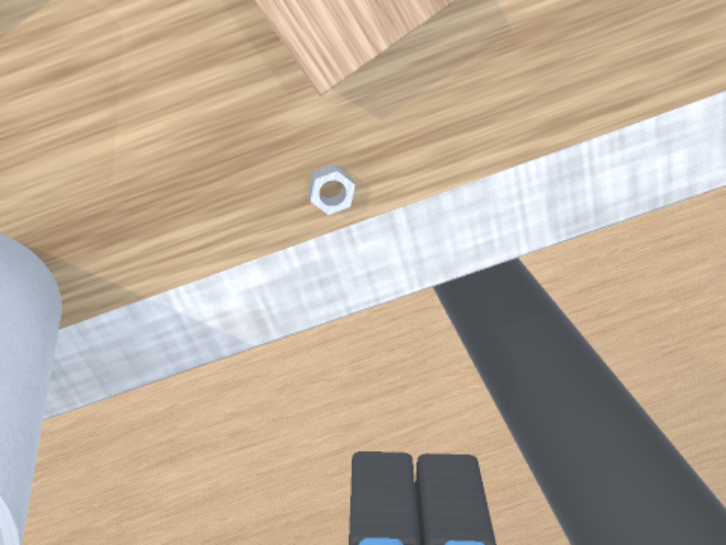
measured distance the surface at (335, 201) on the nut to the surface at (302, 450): 41 in.
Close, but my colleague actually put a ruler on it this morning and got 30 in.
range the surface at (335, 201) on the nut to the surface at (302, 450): 30 in.
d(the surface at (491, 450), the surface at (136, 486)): 19.5 in.
